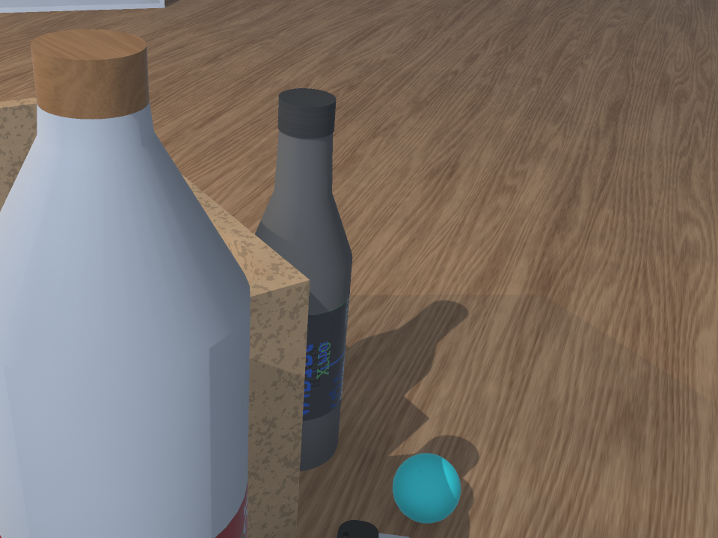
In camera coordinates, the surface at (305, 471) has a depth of 54.6cm.
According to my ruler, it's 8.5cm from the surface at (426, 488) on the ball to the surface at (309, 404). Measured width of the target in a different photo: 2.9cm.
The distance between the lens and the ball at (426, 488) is 49.5cm.
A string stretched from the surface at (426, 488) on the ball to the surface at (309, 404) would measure 8.5cm.
